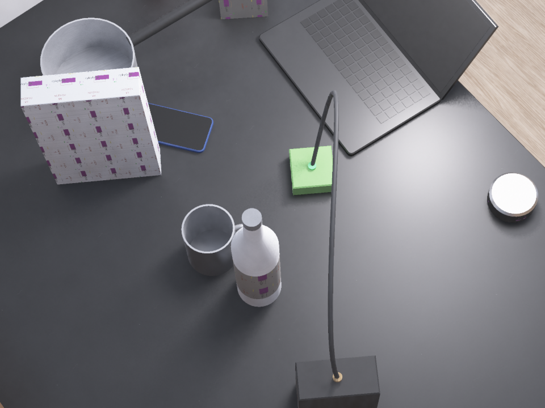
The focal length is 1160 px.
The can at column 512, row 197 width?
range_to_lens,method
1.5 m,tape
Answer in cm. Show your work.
Depth ≈ 150.0 cm (your figure)
Opposite edges: (489, 188), (534, 206)
Apparent span = sqrt((534 - 489)^2 + (206 - 188)^2) = 48 px
Physical span = depth * apparent span / focal length = 150.0 * 48 / 1160 = 6.2 cm
